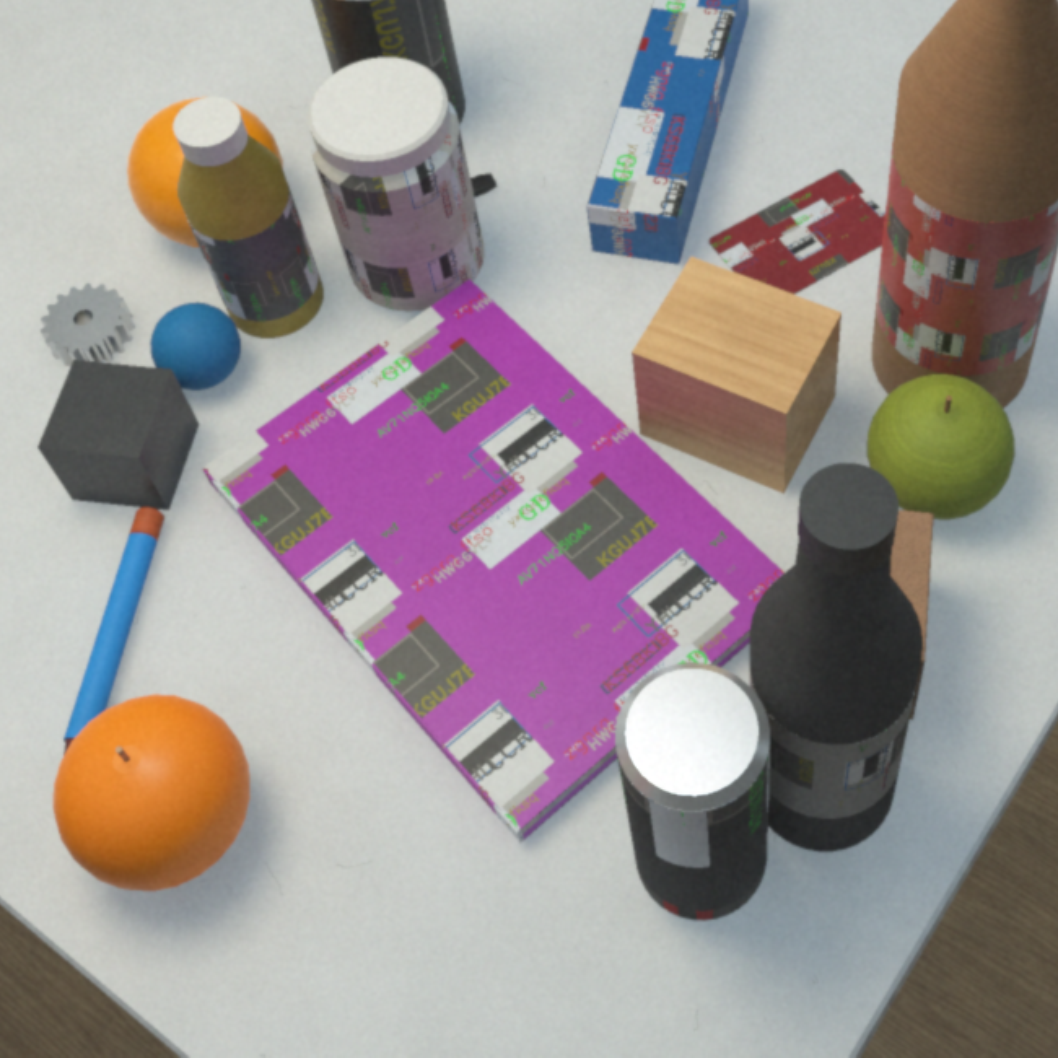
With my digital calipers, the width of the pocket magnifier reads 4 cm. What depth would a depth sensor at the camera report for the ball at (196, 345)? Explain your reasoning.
Physical size ~ 4.1 cm
Endpoints: (165, 314), (227, 376)
Size in the image = sqrt((227 - 165)**2 + (376 - 314)**2) = 88 px
Focal length ~ 1670 px
Distance = focal length * physical size / size in the image = 1670 * 4.1 / 88 = 77.8 cm
